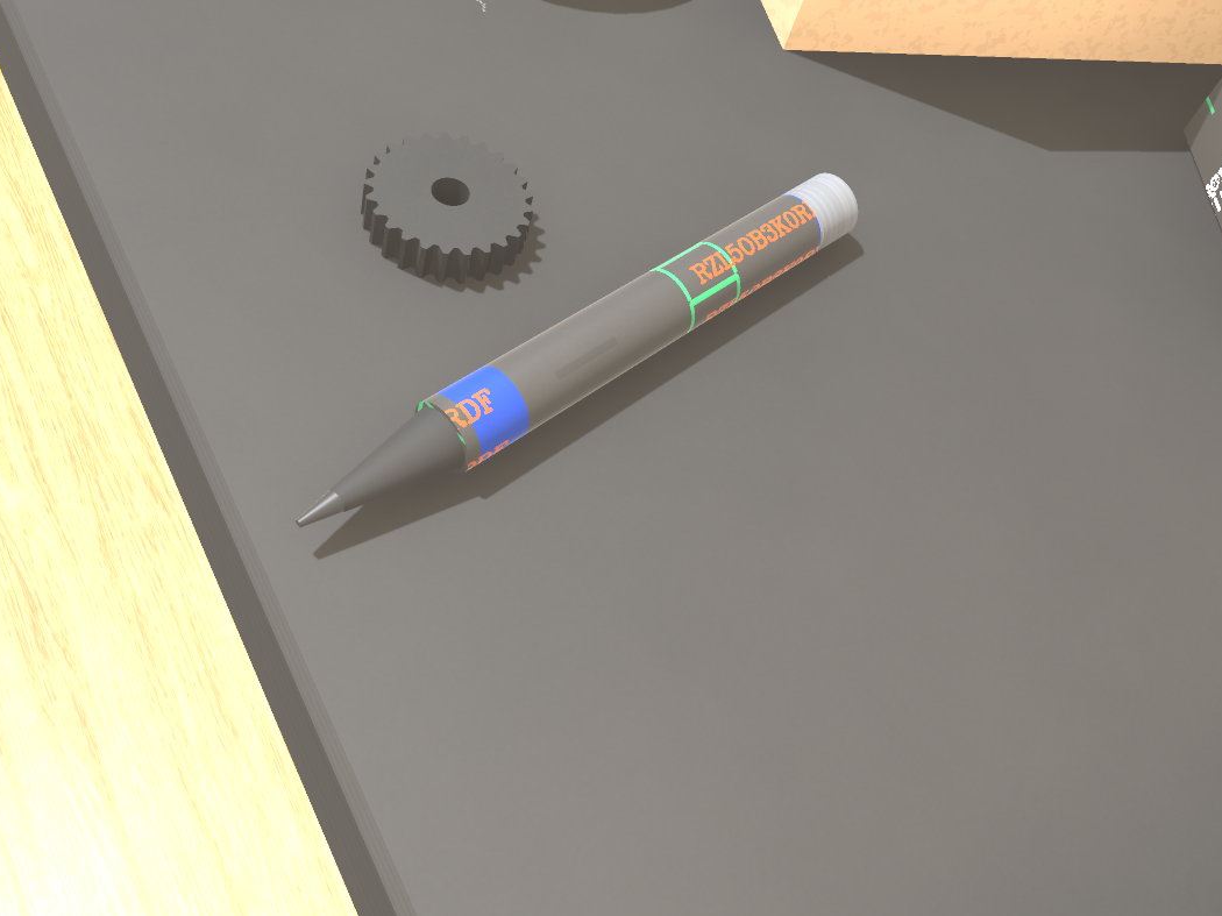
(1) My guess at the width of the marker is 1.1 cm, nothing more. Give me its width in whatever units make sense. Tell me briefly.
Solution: 1.3 cm
